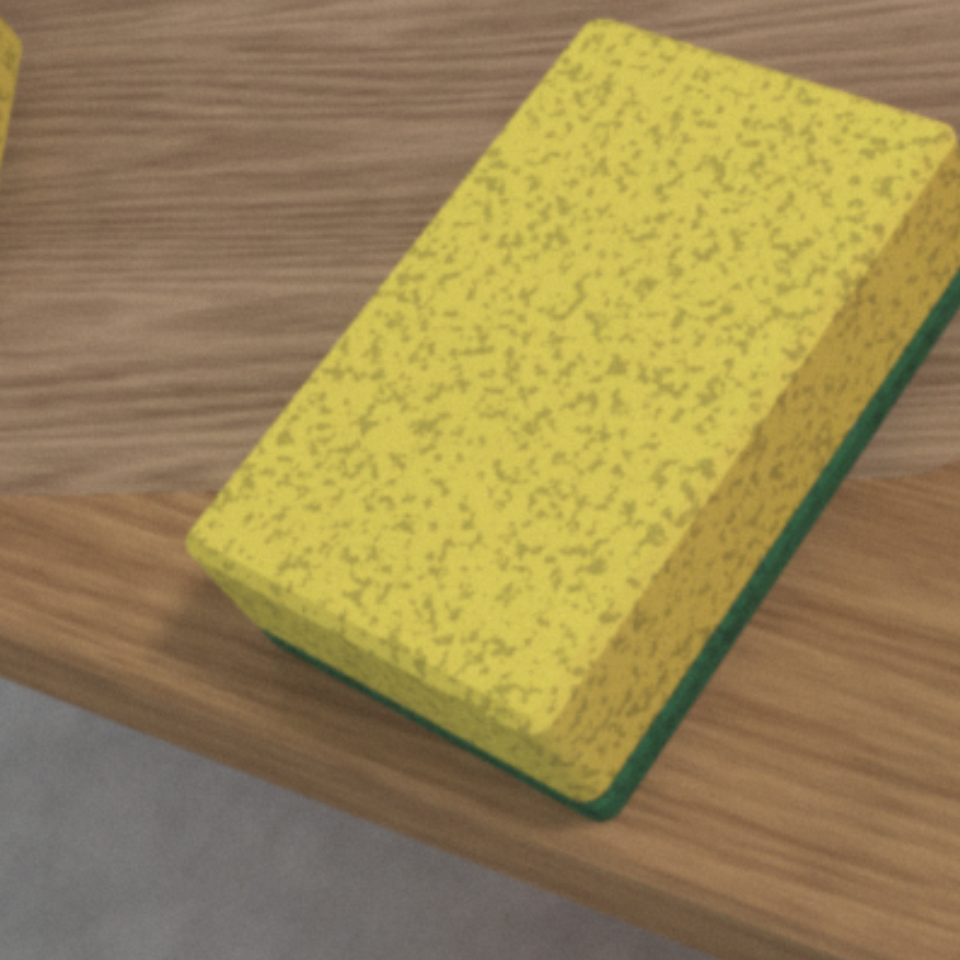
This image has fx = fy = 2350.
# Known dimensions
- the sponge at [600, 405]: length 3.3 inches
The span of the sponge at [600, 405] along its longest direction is 3.3 inches.
